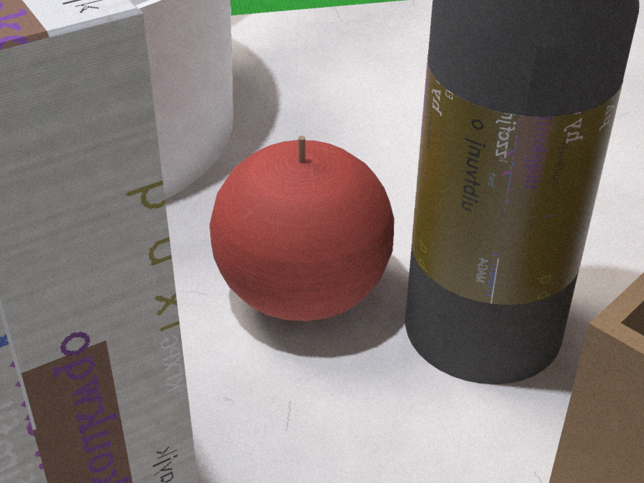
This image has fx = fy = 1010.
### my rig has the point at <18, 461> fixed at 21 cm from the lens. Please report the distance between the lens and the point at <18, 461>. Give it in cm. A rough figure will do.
The depth is 21 cm.

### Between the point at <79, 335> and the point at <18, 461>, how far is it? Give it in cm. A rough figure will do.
I get 3 cm.

